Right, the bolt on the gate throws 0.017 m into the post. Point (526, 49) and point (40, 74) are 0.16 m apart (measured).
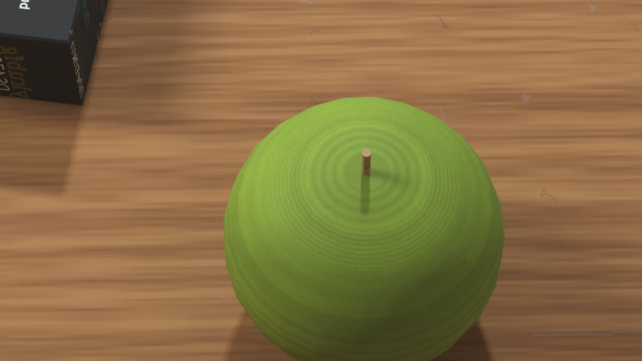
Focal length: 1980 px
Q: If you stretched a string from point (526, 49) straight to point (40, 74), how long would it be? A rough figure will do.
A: 0.16 m
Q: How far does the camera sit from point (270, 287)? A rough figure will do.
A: 0.55 m
